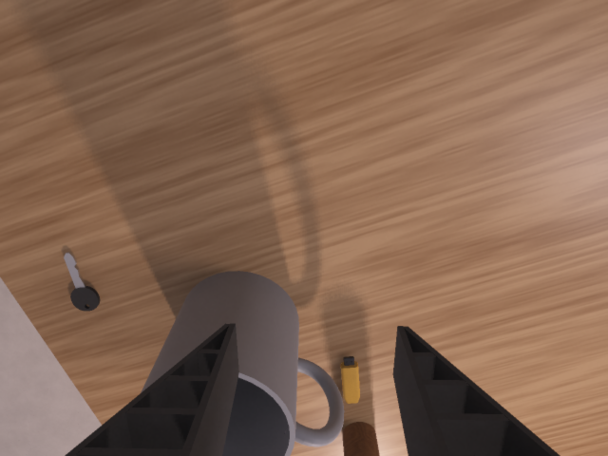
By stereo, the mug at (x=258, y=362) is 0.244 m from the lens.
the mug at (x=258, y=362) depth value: 0.244 m
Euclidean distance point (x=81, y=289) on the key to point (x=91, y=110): 0.13 m
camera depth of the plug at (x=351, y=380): 0.352 m
